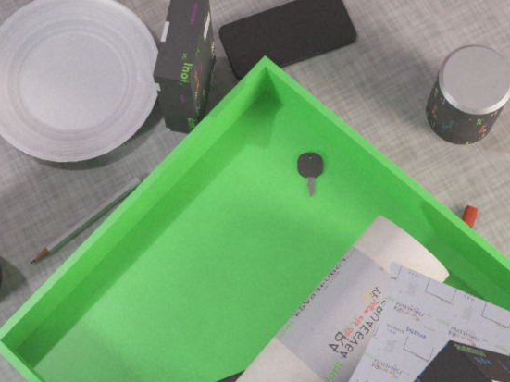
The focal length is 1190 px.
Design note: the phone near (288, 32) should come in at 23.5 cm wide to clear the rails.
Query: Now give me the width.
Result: 6.8 cm
